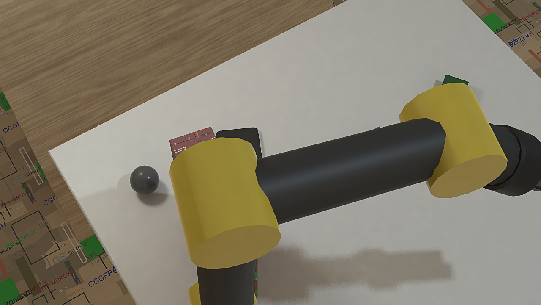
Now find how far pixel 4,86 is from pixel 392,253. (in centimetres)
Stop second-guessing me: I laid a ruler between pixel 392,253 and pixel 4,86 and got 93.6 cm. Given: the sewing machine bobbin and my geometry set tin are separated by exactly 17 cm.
I get 93.6 cm.
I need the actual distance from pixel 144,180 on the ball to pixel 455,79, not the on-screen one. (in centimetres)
I get 64.2 cm.
